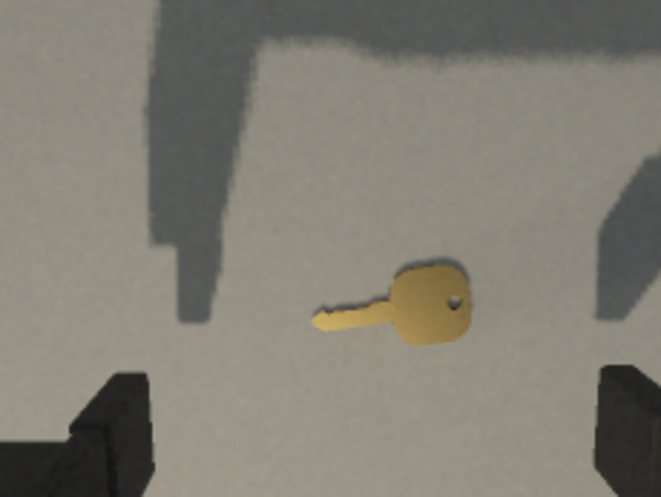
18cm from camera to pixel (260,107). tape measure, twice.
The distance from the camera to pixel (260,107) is 18cm.
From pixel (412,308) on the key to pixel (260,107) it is 6cm.
